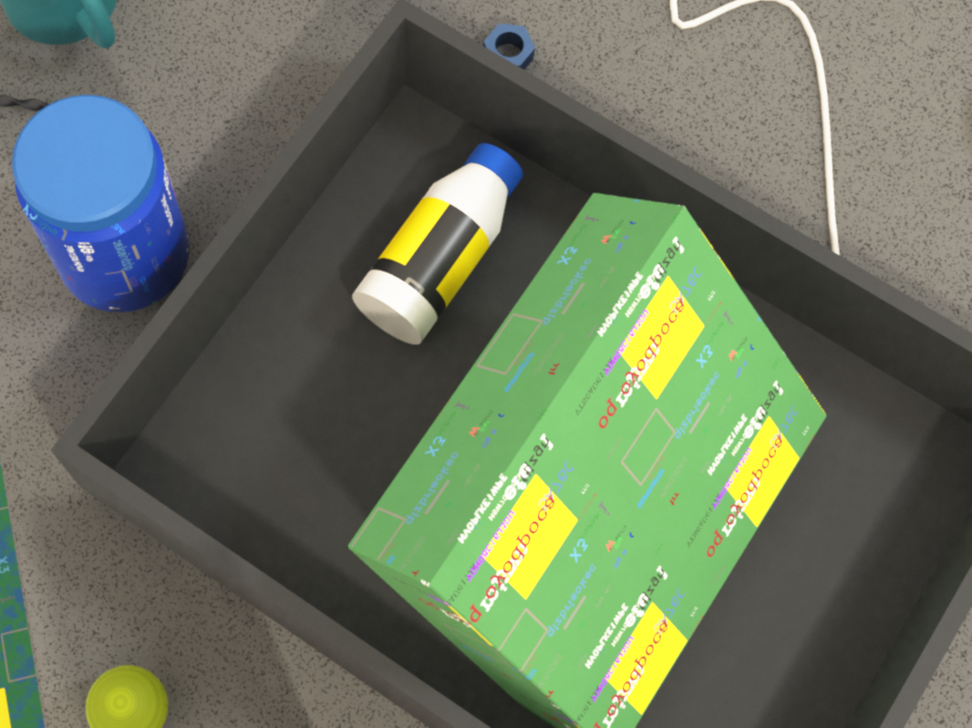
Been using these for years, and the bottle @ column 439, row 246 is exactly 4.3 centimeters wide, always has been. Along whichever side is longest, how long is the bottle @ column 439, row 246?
11.5 centimeters
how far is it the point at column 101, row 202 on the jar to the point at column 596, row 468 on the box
26.2 centimeters
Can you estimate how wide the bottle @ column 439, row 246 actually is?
4.3 centimeters
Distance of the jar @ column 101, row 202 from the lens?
73.1 centimeters
